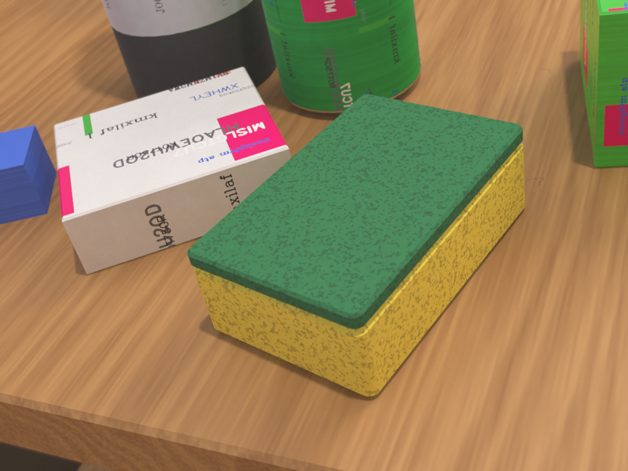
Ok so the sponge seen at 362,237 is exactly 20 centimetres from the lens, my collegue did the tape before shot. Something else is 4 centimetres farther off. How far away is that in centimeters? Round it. 24
